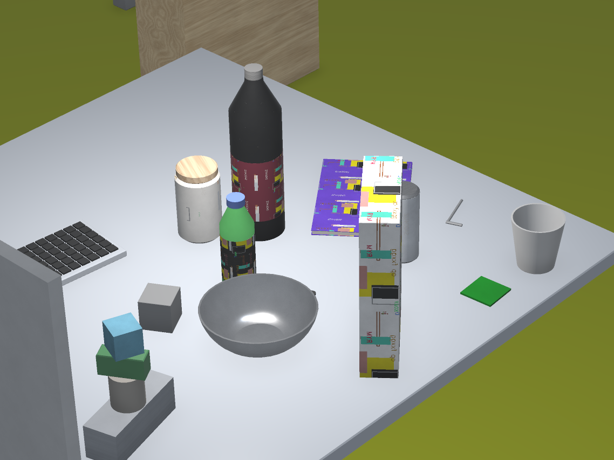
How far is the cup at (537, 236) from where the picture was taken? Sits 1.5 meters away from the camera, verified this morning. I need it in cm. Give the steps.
Distance from the camera = 150.0 cm, as given
So the depth is 150.0 cm.
